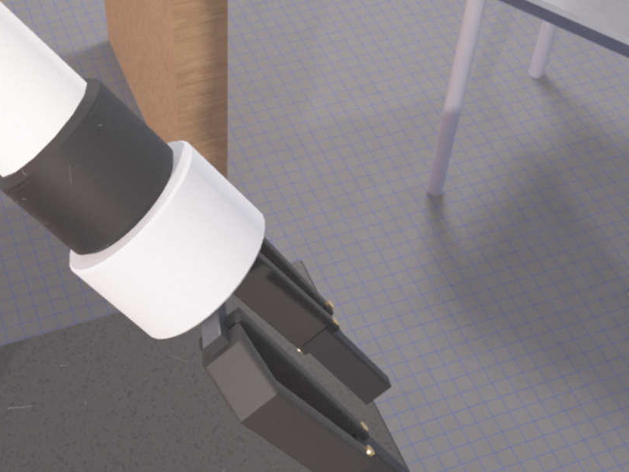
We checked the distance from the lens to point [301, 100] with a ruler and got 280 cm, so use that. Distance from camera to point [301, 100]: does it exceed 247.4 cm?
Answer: yes
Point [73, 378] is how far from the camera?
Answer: about 108 cm
